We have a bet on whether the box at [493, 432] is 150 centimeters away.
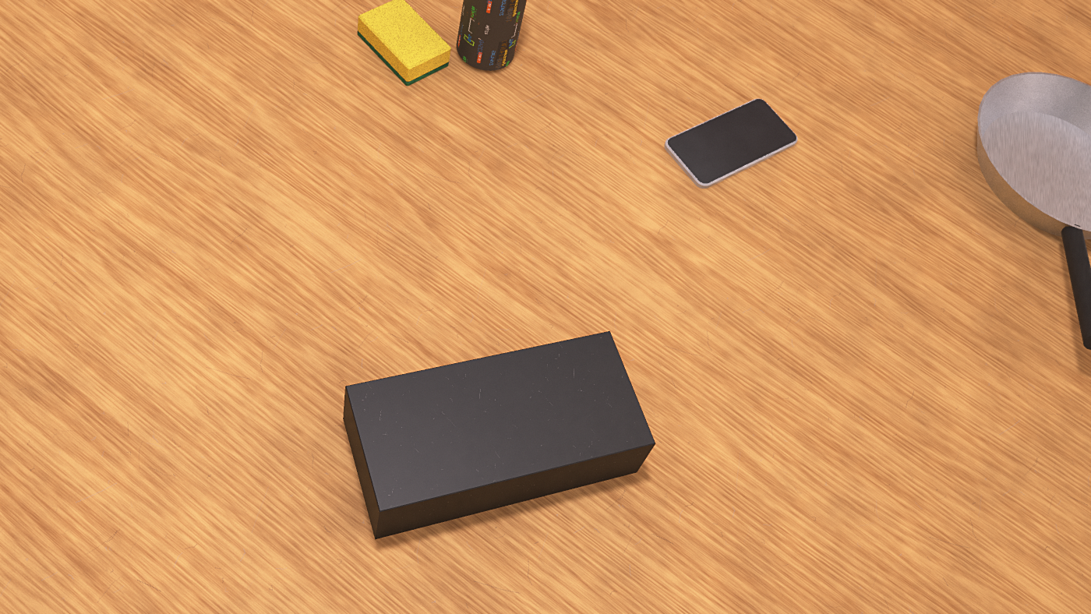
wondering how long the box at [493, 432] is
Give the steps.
Depth ~ 93.2 cm
Endpoints: (355, 464), (634, 392)
Span in pixels = sqrt((634 - 355)**2 + (464 - 392)**2) = 288 px
Focal length ~ 1090 px
True span = depth * span in pixels / focal length = 93.2 * 288 / 1090 = 24.6 cm
